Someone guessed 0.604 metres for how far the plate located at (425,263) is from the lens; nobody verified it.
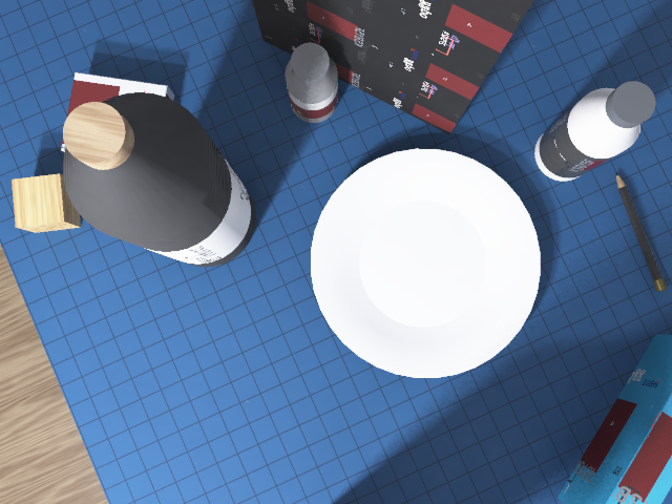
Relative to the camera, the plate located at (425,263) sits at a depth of 0.656 metres.
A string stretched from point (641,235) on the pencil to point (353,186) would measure 0.259 metres.
